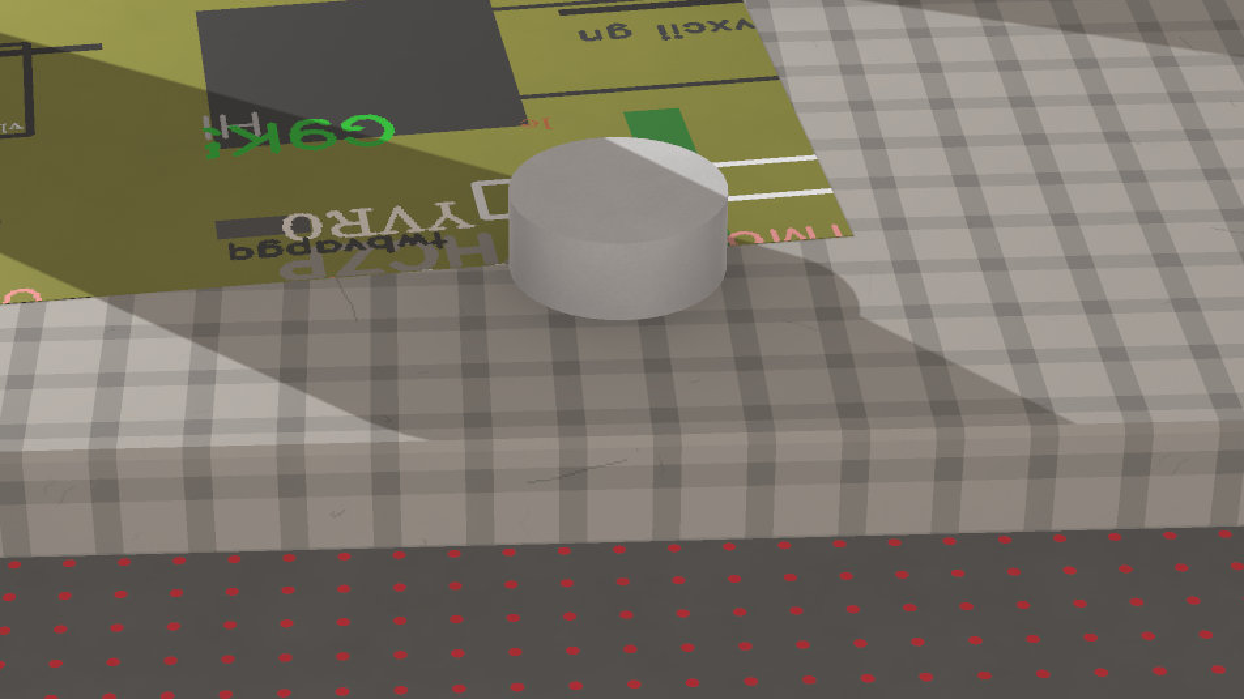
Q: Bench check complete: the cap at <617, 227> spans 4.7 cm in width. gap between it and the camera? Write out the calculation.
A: Physical size ≈ 4.7 cm, as given
Opposite edges: (508, 228), (727, 228)
Apparent size = 727 - 508 = 219 px
Focal length ≈ 3340 px
Depth = focal length * physical size / apparent size = 3340 * 4.7 / 219 = 71.7 cm
